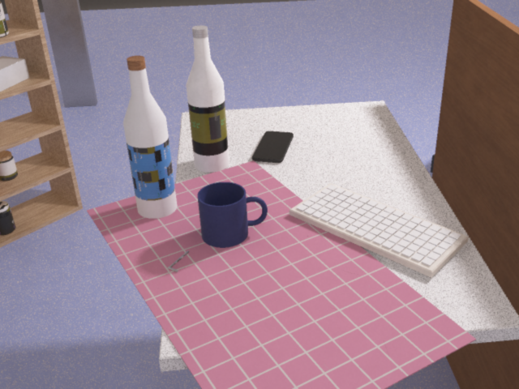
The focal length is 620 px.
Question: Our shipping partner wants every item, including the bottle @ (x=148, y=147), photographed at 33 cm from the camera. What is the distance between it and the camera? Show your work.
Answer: Physical size: about 7.2 cm
Opposite edges: (126, 139), (167, 134)
Size in pixels = sqrt((167 - 126)^2 + (139 - 134)^2) = 41 px
Depth = focal length * physical size / size in pixels = 620 * 7.2 / 41 = 108.9 cm
